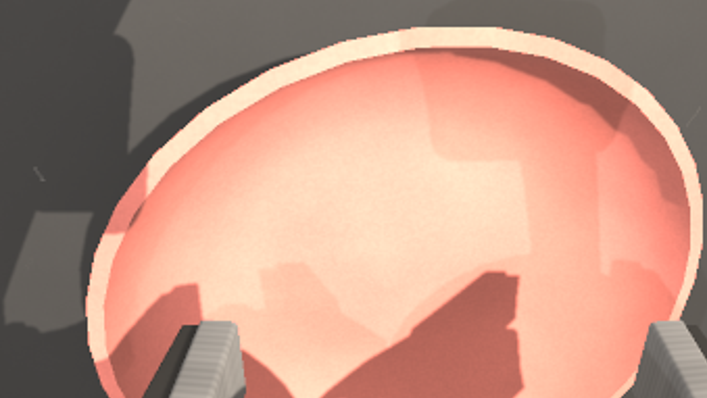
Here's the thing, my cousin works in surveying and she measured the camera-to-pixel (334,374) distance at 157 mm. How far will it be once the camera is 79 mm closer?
78 mm.

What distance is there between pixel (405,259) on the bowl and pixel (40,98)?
~82 mm.

